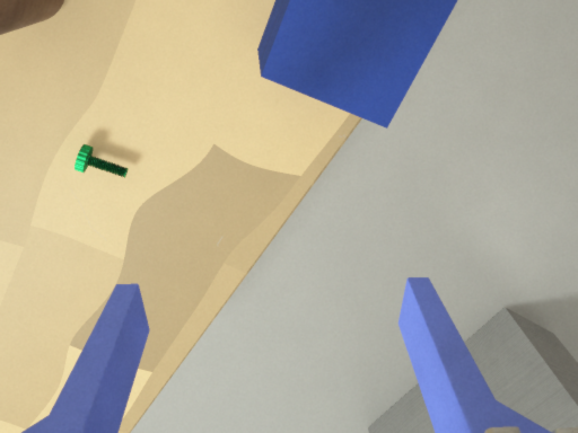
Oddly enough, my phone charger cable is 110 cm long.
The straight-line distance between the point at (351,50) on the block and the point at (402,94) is 2.7 cm.
